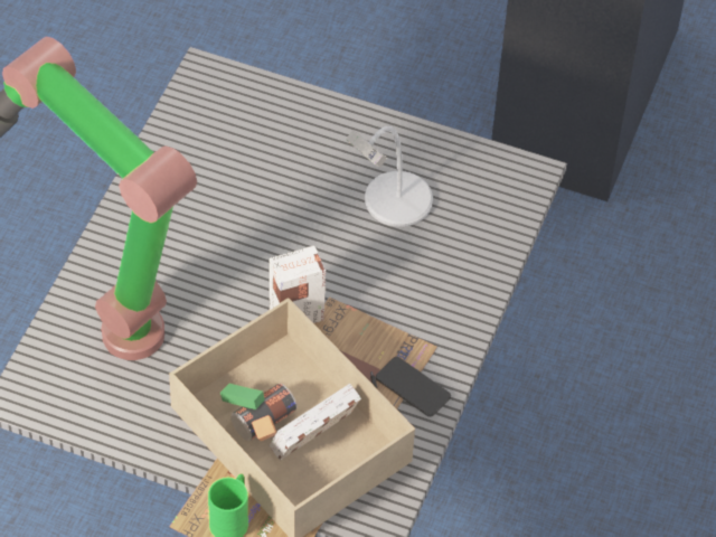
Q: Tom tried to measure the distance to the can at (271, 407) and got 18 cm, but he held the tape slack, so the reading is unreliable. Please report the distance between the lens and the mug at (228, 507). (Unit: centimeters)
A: 460
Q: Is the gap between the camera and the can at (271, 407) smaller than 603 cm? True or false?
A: true
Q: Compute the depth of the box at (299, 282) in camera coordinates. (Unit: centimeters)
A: 475
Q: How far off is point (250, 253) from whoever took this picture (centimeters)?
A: 499
